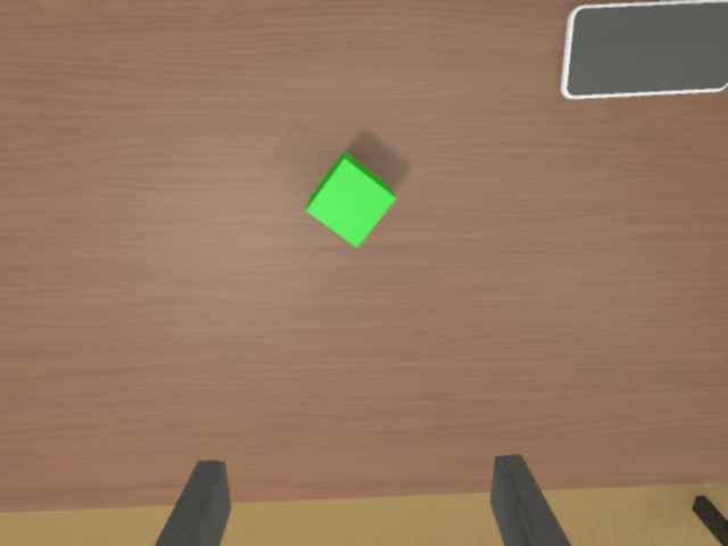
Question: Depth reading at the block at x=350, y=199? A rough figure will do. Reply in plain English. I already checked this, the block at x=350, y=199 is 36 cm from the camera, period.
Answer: Depth: 36 cm.

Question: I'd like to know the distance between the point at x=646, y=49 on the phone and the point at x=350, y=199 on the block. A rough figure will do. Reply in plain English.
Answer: I get 27 cm.

